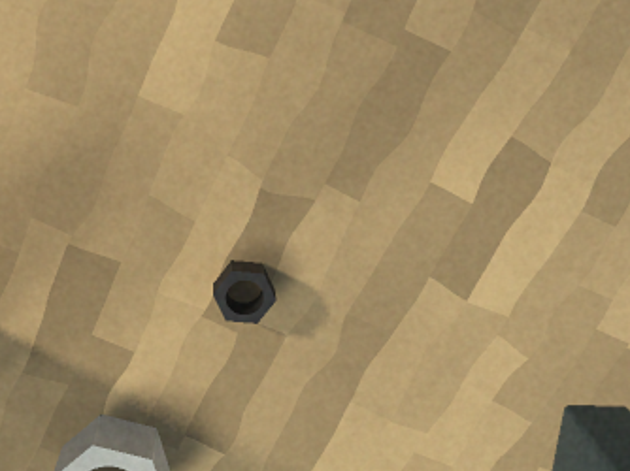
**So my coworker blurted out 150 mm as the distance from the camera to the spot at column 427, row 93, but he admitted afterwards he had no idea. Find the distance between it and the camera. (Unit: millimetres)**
165 mm

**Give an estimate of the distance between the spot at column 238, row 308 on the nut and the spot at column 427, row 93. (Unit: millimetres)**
64 mm

